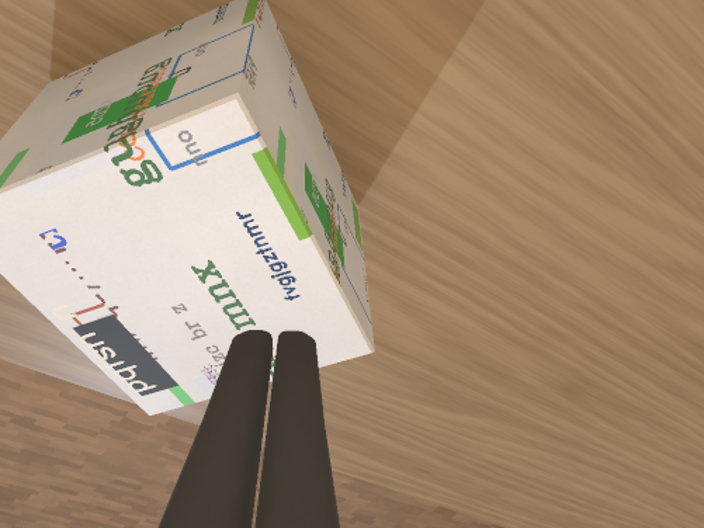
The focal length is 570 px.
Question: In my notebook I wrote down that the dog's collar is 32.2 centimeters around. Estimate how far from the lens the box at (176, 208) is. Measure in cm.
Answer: around 13.3 centimeters

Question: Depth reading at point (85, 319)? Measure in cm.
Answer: around 15.4 centimeters

